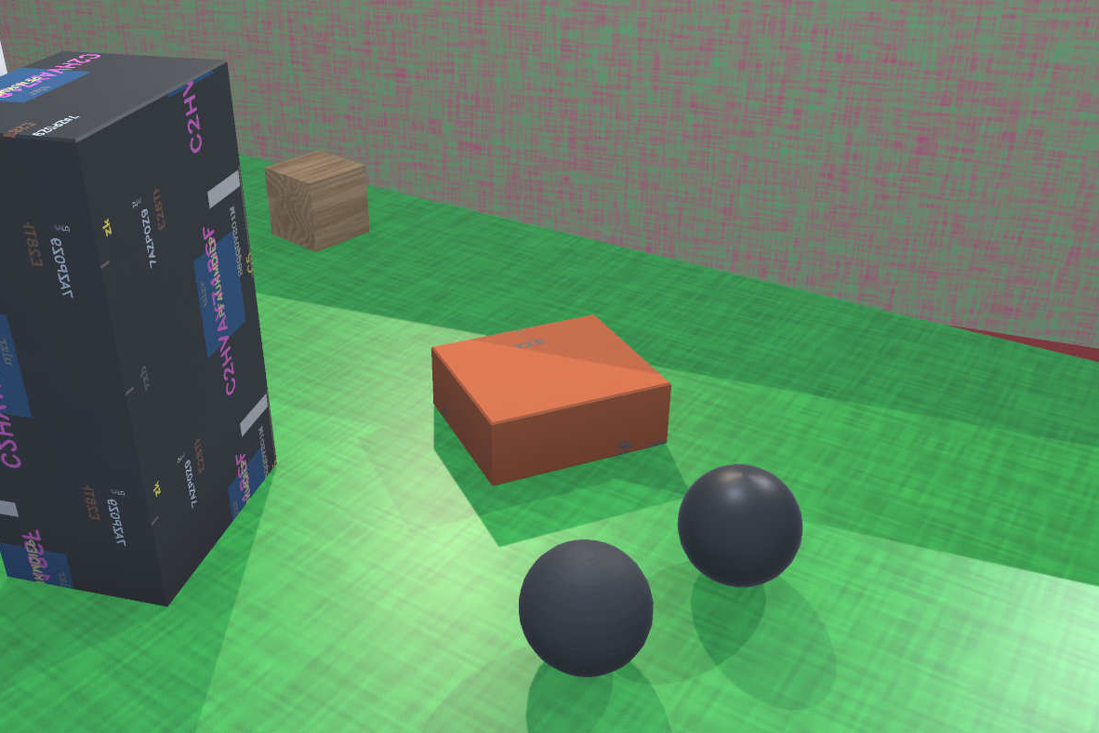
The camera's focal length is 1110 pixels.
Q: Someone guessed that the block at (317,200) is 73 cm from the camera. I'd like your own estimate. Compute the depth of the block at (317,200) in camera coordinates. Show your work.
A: Physical size ≈ 6.0 cm
Endpoints: (268, 206), (366, 195)
Size in pixels = √((366 - 268)² + (206 - 195)²) = 99 px
Distance from the camera = focal length · physical size / size in pixels = 1110 · 6.0 / 99 = 67.3 cm
